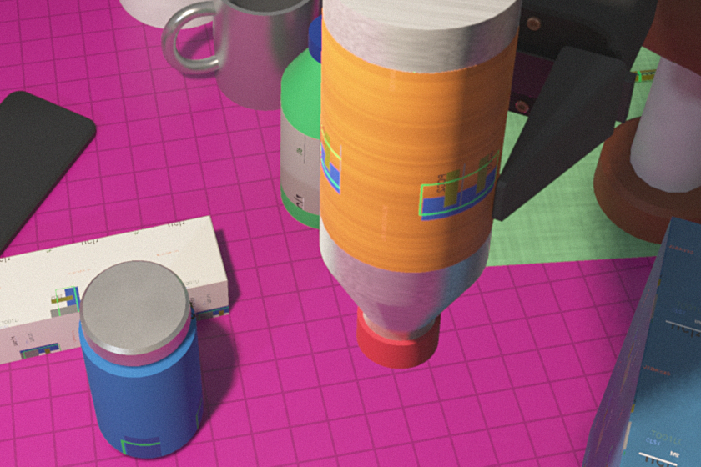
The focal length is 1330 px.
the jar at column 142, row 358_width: 57 millimetres
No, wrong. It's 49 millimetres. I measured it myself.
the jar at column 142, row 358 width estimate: 49 millimetres
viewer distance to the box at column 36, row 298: 649 millimetres
